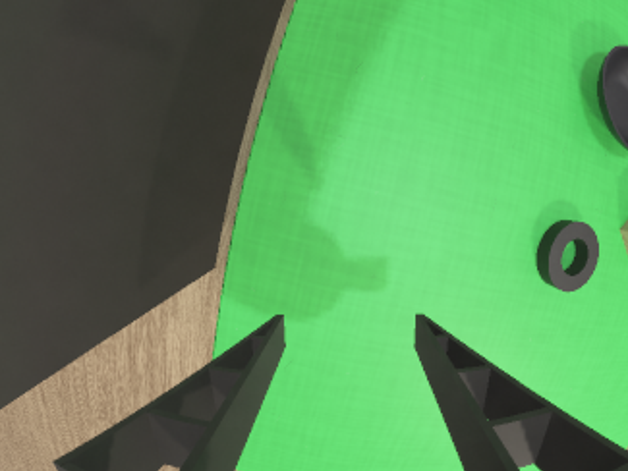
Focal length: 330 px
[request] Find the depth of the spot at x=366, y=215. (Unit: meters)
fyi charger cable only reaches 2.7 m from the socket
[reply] 0.24 m
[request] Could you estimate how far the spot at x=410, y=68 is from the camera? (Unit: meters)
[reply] 0.221 m
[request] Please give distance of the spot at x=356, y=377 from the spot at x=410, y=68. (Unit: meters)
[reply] 0.253 m
